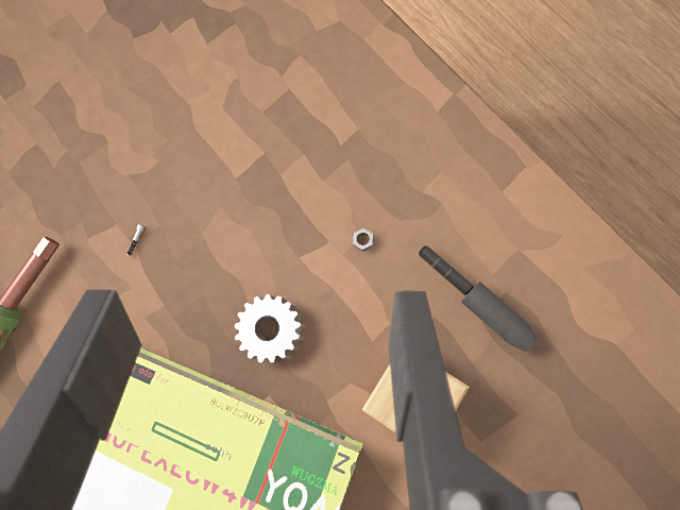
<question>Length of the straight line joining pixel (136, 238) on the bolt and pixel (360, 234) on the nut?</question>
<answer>Approximately 12 cm.</answer>
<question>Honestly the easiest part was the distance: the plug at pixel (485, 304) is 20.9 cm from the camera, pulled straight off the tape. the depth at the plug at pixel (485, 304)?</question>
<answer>20.9 cm.</answer>
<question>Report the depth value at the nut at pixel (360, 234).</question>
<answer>Approximately 23.4 cm.</answer>
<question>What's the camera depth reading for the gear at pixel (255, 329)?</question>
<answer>Approximately 22.3 cm.</answer>
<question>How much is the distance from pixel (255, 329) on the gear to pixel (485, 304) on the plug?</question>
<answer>Approximately 10.7 cm.</answer>
